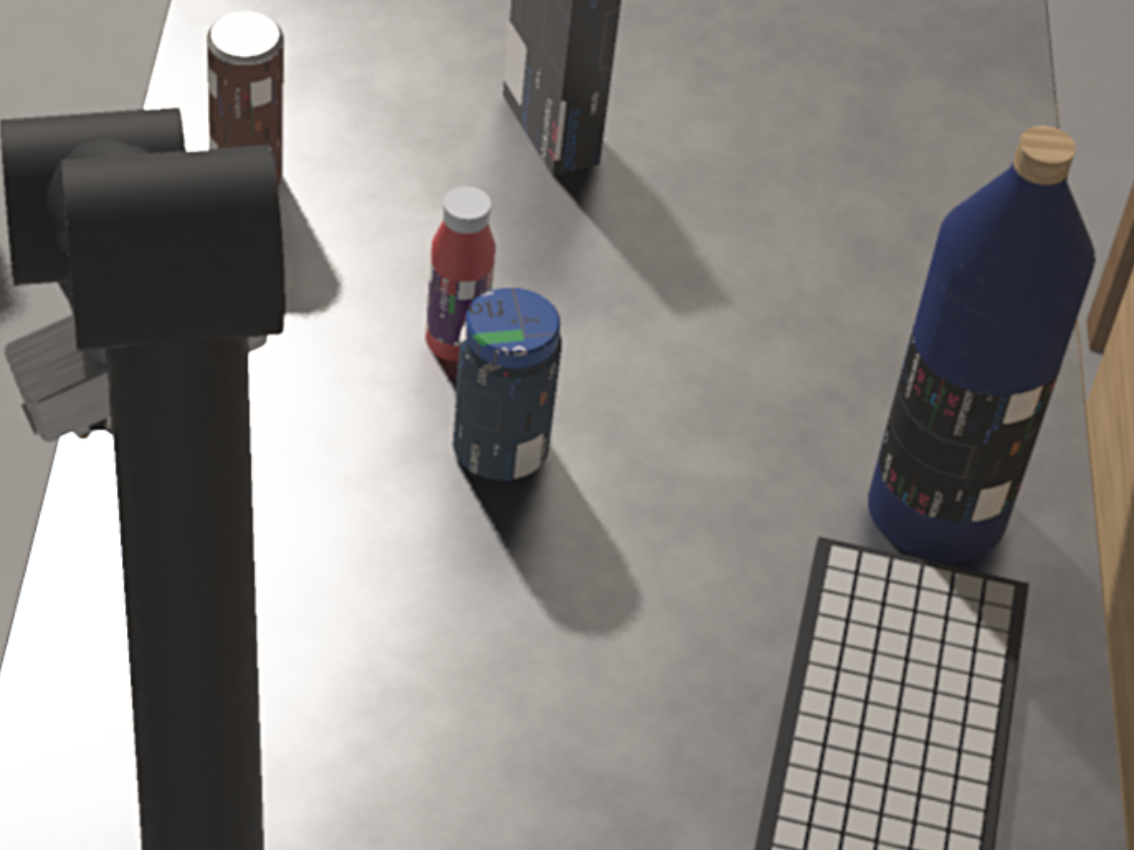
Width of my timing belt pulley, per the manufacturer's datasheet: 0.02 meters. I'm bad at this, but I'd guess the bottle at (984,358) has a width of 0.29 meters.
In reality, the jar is 0.06 meters wide.
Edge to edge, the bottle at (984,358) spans 0.09 meters.
